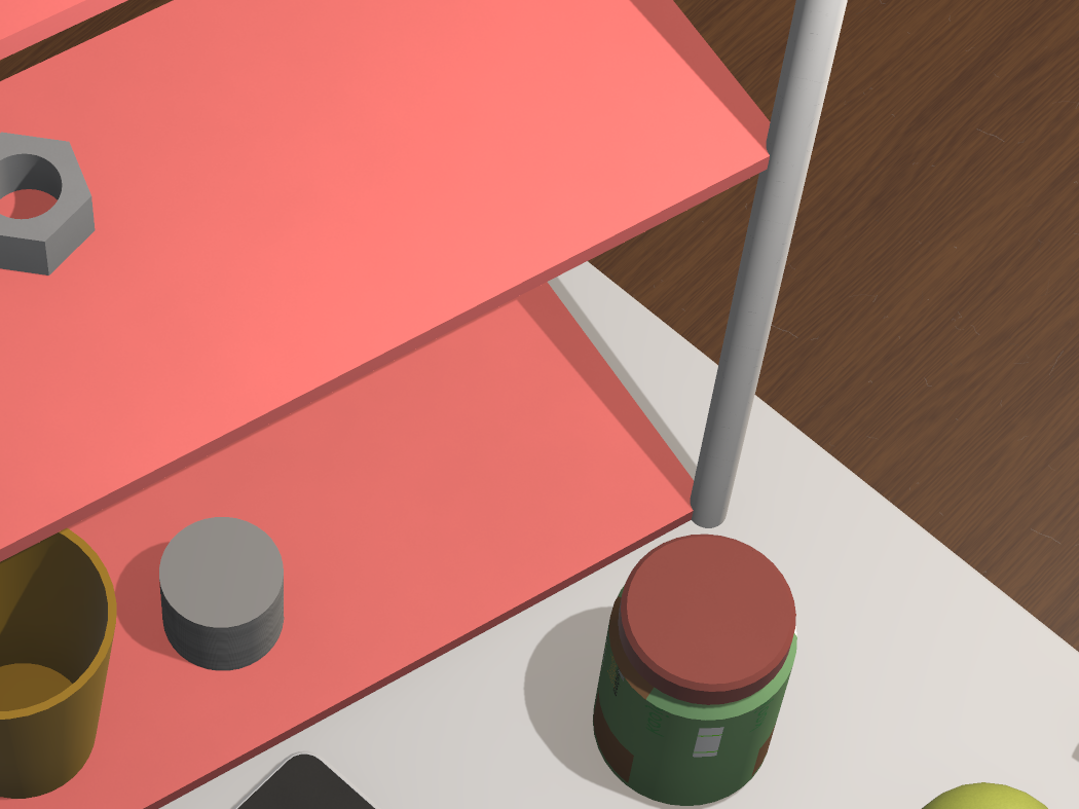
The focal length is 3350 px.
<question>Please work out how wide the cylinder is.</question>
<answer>4.6 cm</answer>
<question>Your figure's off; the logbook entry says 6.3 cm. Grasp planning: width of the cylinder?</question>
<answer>6.3 cm</answer>
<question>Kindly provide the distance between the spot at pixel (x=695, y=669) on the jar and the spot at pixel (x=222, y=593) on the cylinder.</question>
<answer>25.8 cm</answer>
